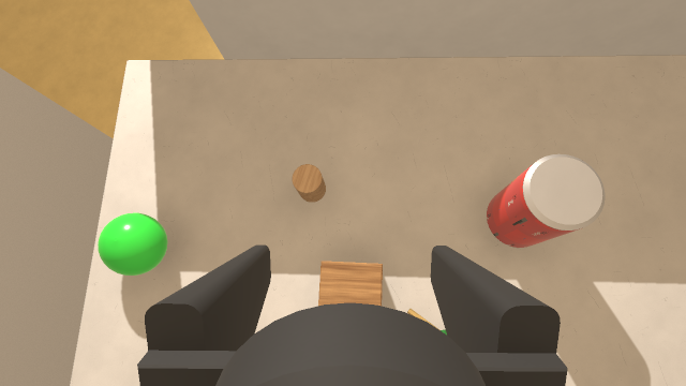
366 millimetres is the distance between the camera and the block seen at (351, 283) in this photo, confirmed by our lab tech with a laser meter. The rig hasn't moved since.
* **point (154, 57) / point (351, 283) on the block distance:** 1133 millimetres.
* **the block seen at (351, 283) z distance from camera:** 366 millimetres.
